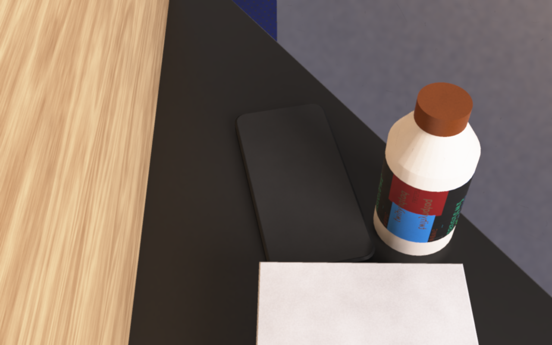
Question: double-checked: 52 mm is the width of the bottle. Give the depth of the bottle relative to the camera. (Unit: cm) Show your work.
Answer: True span ≈ 5.2 cm (as stated)
Opposite edges: (384, 154), (470, 182)
Apparent span = √((470 − 384)² + (182 − 154)²) = 90 px
Focal length ≈ 650 px
Depth = focal length × true span / apparent span = 650 × 5.2 / 90 = 37.6 cm
